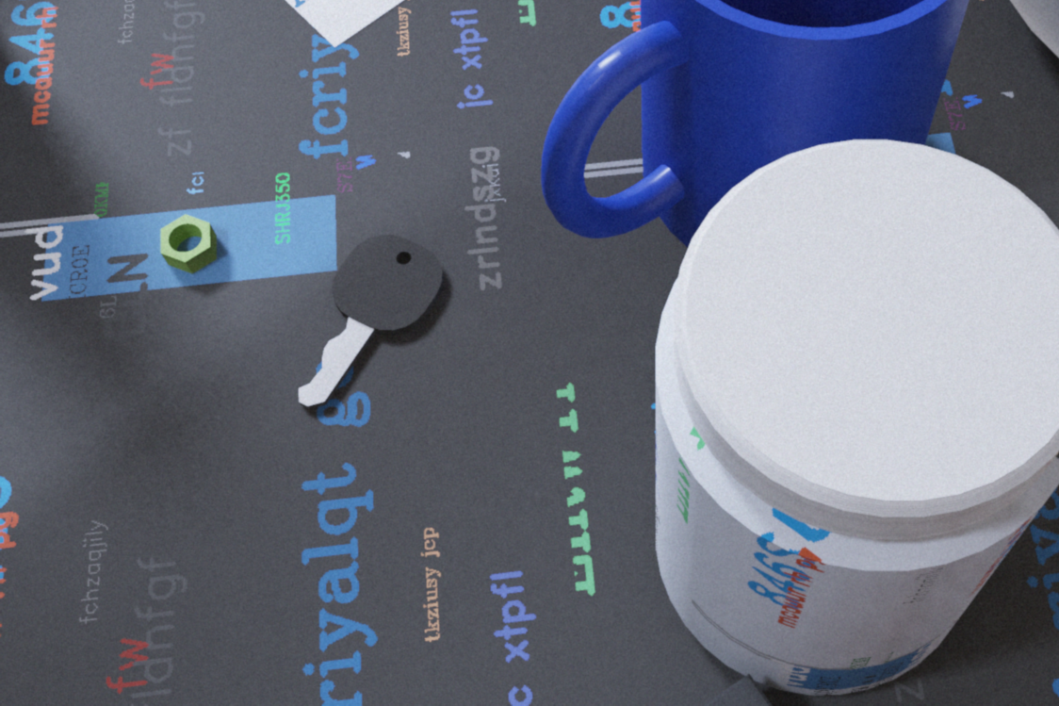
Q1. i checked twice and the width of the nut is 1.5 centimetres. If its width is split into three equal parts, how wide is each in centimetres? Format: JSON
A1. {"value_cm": 0.5}

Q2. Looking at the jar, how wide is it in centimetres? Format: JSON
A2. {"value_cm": 7.4}

